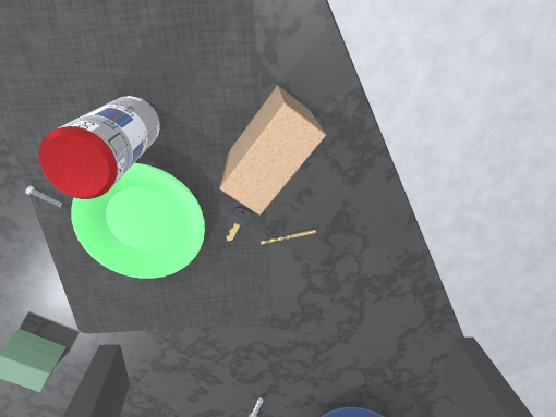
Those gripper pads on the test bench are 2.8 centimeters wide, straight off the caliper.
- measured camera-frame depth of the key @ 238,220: 41.5 centimeters.
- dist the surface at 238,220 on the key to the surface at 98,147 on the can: 20 centimeters.
